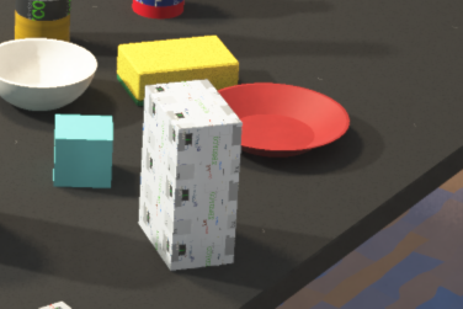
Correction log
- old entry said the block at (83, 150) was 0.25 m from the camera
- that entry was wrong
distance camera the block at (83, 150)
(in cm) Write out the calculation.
Real size ~ 5.6 cm
Edge pixels: (54, 150), (111, 152)
Size in the image = sqrt((111 - 54)**2 + (152 - 150)**2) = 57 px
Focal length ~ 2770 px
Depth = focal length * real size / size in the image = 2770 * 5.6 / 57 = 272.1 cm
